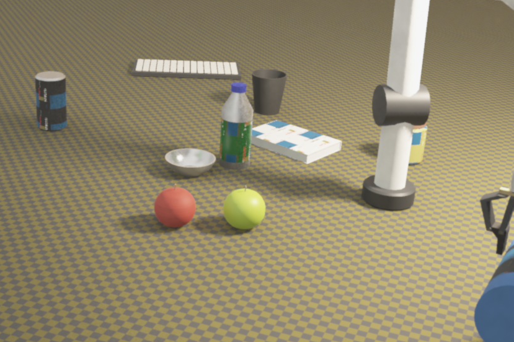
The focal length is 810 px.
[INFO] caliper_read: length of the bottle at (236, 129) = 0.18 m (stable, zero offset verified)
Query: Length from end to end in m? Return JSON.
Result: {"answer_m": 0.18}
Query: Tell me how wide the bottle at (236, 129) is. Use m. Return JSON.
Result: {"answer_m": 0.06}
